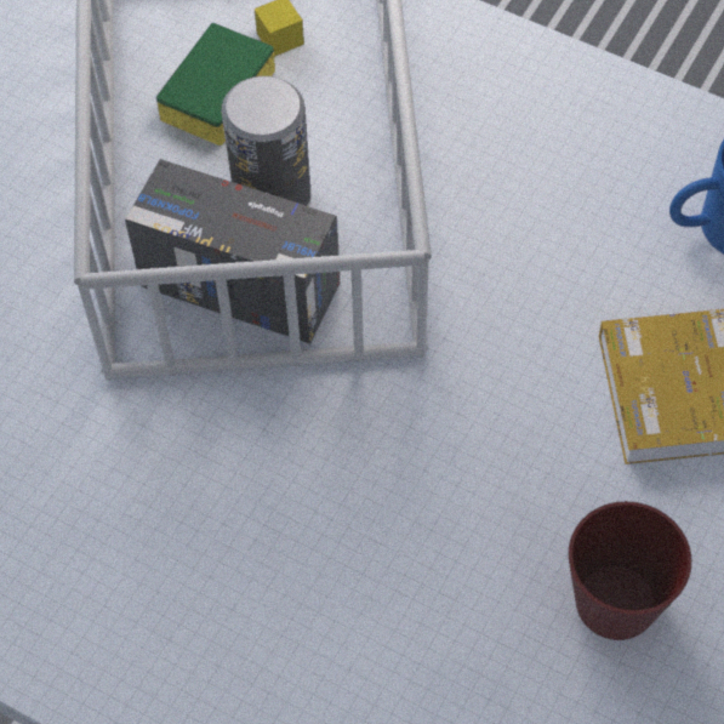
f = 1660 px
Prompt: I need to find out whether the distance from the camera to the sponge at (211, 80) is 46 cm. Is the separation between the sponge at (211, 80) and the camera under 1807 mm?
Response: Yes.

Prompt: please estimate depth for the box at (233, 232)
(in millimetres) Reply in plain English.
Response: 1286 mm from the camera.

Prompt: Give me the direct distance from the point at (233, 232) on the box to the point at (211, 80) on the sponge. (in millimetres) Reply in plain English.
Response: Estimated: 217 mm.

